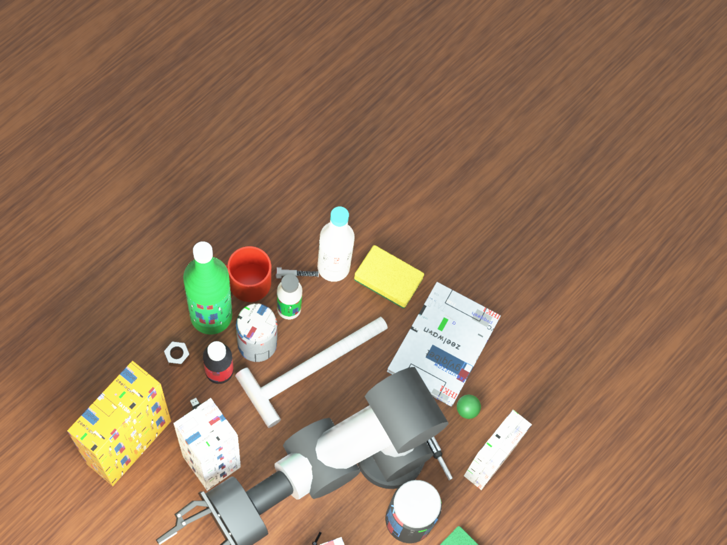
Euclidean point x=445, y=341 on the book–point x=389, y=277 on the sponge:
0.5 feet.
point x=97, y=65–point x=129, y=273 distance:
1.4 feet.
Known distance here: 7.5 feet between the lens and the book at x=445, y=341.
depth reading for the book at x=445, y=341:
7.5 feet.
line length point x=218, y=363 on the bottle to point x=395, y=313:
1.1 feet.
